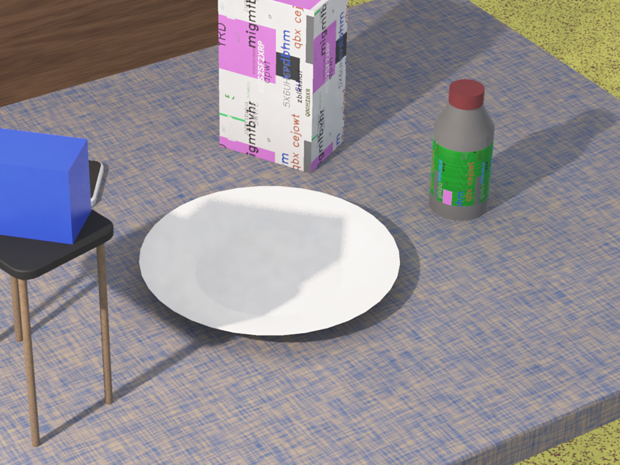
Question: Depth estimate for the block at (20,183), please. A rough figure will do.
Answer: 131 cm.

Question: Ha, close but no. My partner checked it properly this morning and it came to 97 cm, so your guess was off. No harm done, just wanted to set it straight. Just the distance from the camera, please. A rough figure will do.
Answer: 97 cm.

